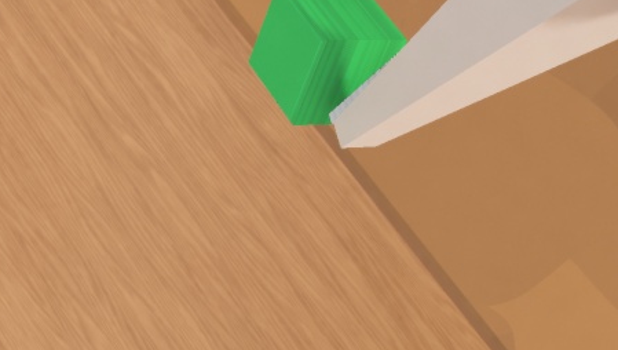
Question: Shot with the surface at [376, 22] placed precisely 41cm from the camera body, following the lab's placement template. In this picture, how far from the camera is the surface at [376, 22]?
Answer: 41cm.

